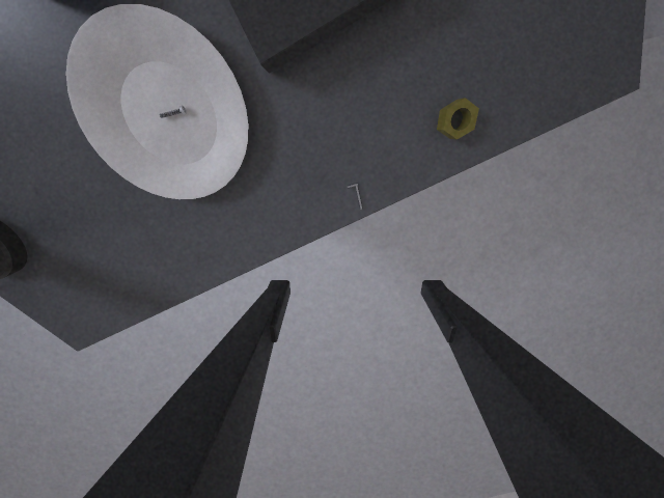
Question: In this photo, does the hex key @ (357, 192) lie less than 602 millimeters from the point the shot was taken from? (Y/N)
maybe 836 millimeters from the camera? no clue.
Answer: Y

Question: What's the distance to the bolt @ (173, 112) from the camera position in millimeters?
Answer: 240 millimeters

